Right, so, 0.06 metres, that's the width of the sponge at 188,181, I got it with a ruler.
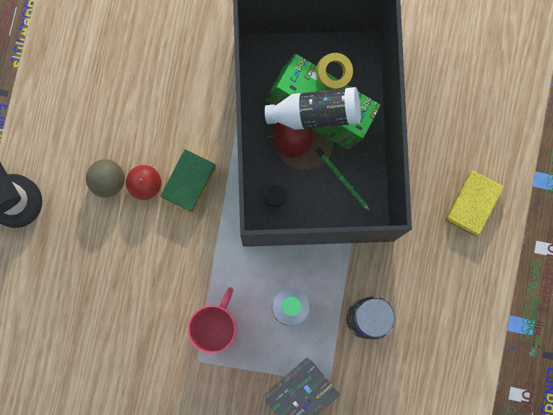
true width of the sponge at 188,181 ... 0.06 metres
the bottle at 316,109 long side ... 0.15 metres
